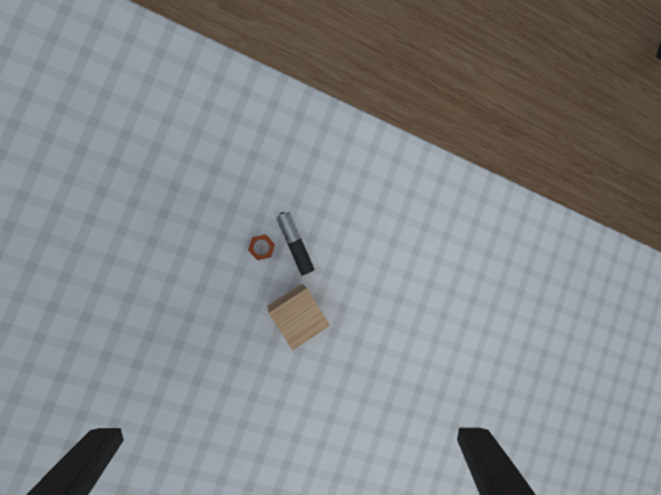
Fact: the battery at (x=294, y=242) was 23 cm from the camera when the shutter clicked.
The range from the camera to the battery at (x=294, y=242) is 23 cm.
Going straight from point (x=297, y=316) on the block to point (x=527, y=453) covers 22.6 cm.
